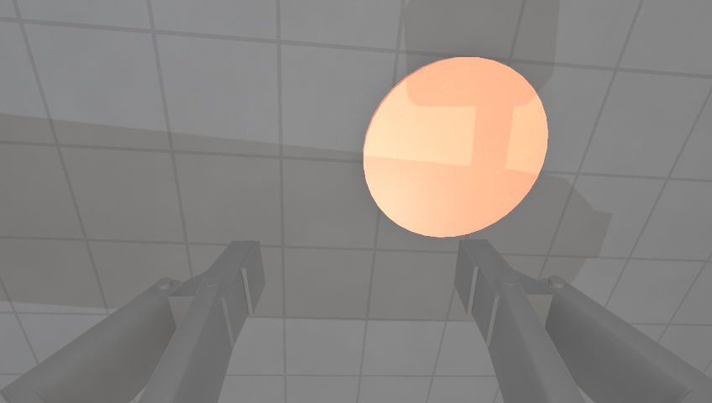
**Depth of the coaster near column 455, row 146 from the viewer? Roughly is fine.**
15 cm

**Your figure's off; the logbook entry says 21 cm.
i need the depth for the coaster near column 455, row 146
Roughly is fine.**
21 cm

